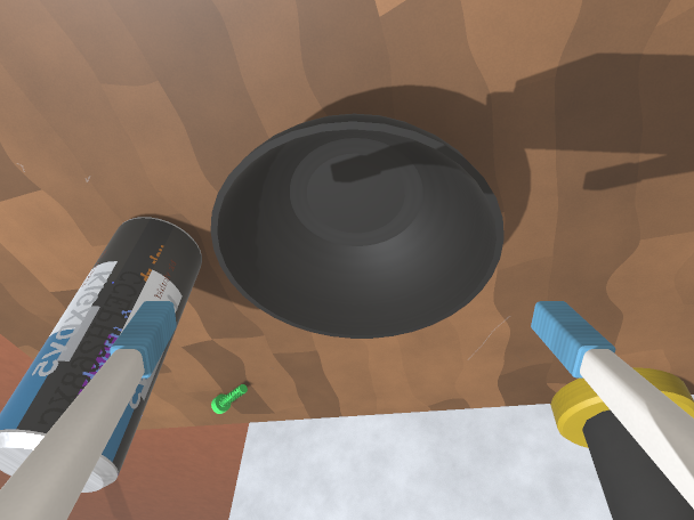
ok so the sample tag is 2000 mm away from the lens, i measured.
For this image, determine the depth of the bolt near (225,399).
380 mm.
